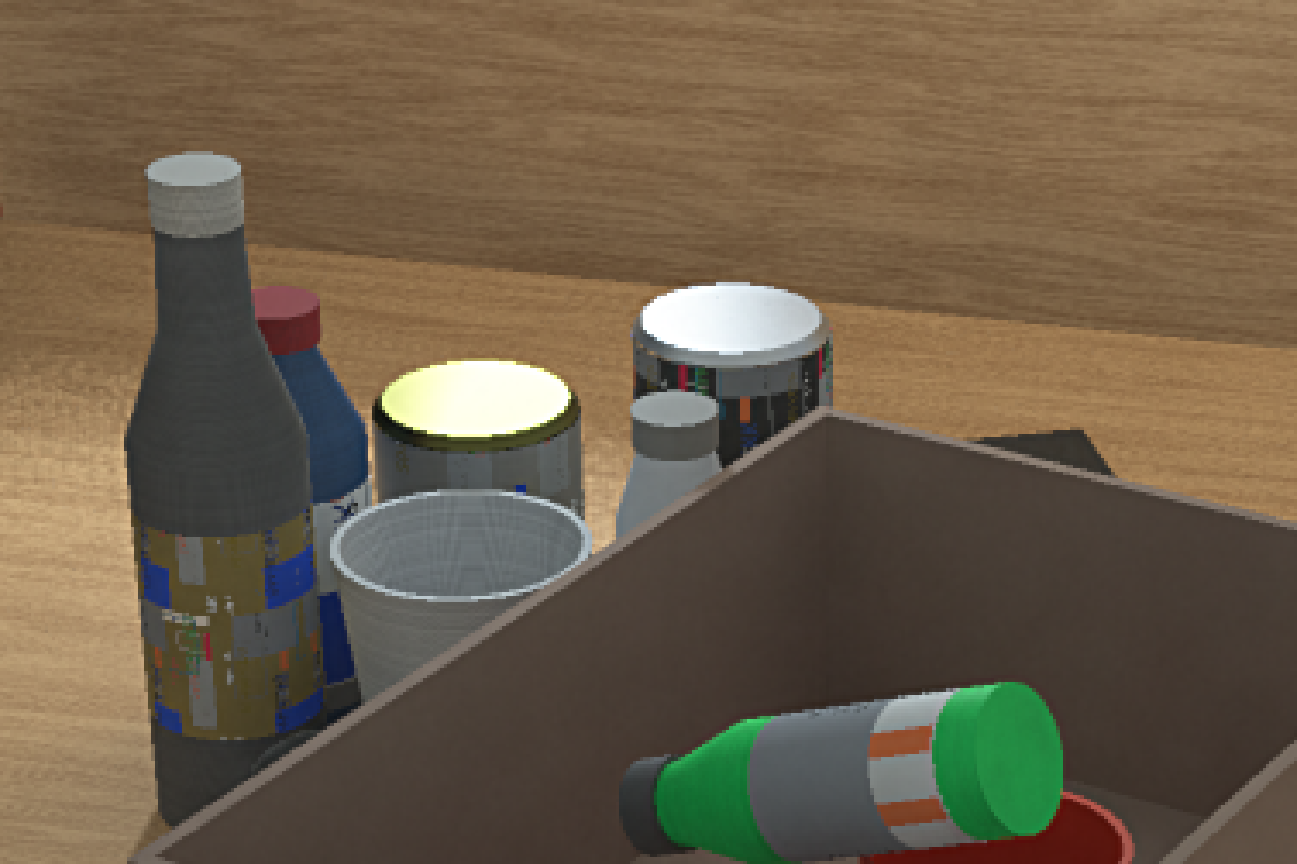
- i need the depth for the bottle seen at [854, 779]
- 130 cm
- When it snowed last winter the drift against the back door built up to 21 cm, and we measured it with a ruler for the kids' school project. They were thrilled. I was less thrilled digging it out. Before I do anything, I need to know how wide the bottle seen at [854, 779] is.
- 4 cm
